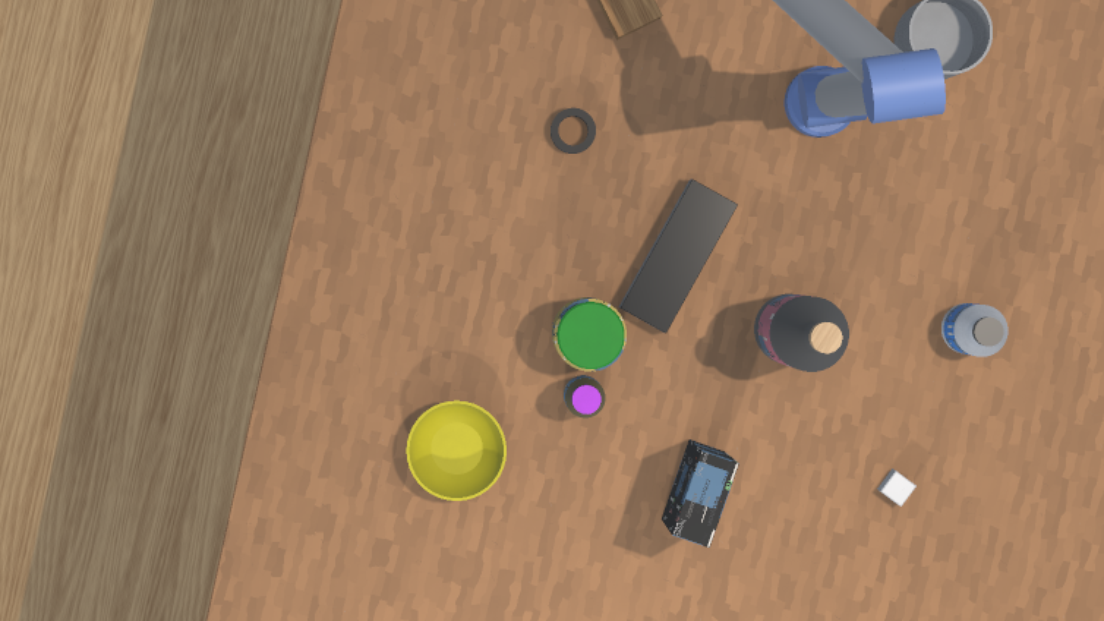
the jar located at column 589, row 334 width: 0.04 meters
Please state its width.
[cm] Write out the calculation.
Actual size ≈ 4.0 cm (from the question)
No estimate is needed, so the answer is 4.0 cm.
